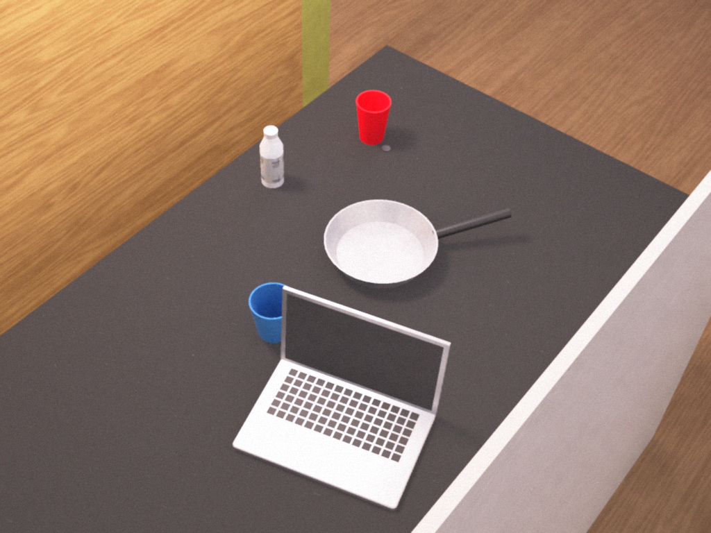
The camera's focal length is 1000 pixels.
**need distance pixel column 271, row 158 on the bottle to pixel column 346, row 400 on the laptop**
about 61 cm

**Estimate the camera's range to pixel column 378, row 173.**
about 230 cm

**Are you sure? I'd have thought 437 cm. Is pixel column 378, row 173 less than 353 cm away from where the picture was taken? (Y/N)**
Y

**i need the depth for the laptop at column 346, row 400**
about 187 cm

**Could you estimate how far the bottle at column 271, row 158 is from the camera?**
about 219 cm

